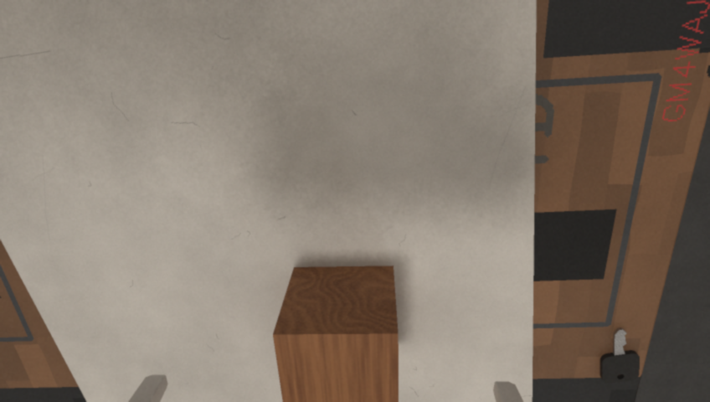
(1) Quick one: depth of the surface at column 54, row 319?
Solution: 263 mm
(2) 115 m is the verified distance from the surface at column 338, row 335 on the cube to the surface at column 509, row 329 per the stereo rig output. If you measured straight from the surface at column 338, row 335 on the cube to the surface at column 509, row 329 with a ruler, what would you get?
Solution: It looks closer to 115 mm, so I'd double-check that 115 m.
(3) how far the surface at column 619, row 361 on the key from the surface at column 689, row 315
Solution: 970 mm
